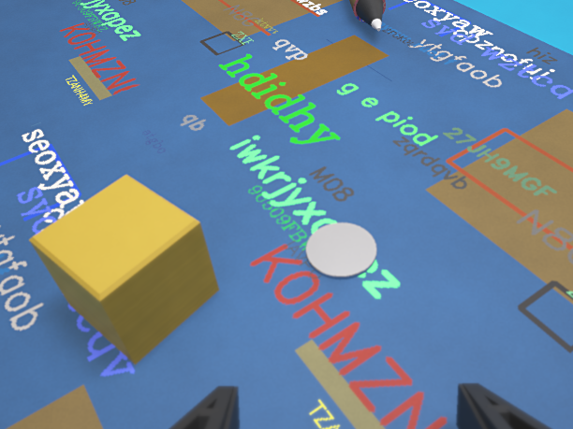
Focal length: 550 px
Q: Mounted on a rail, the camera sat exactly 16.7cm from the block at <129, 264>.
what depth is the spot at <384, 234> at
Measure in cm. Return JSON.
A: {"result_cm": 21.9}
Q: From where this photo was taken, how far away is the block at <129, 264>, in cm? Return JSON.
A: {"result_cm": 16.7}
